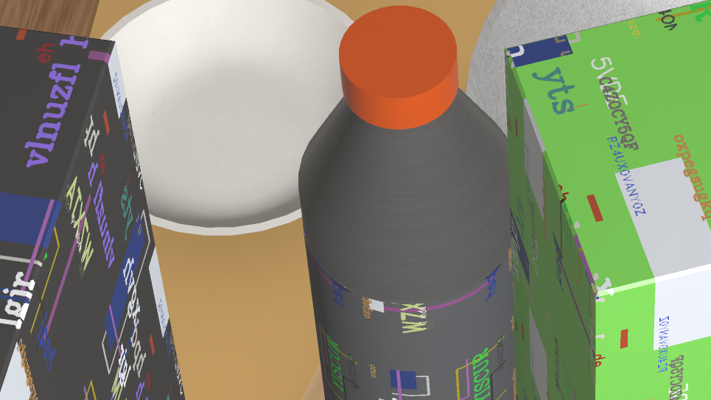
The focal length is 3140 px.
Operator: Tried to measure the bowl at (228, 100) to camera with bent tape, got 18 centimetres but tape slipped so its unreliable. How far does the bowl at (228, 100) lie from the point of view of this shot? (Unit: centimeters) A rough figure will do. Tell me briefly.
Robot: About 101 centimetres from the camera.
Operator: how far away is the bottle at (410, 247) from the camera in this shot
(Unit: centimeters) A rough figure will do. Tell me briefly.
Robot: 82 centimetres or so.
